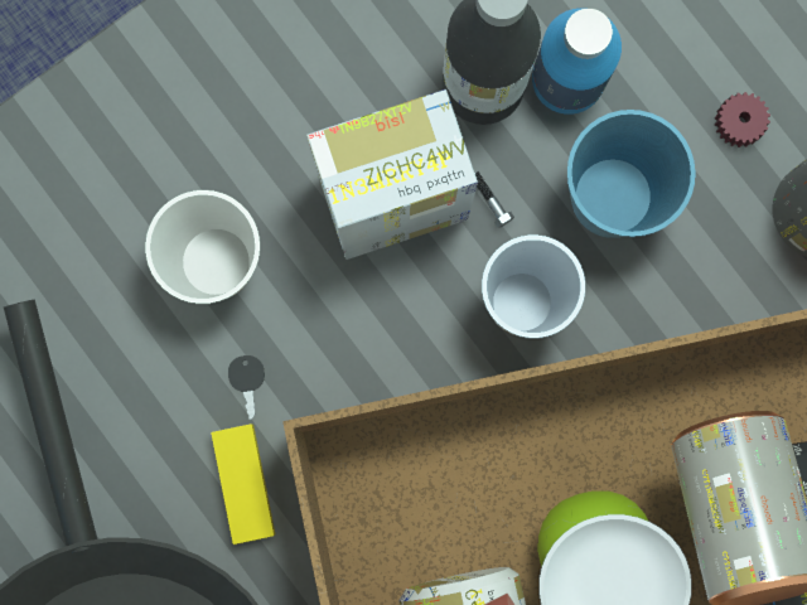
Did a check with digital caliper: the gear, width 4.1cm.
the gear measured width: 4.1cm
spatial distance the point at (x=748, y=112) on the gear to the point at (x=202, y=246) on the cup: 46.1cm
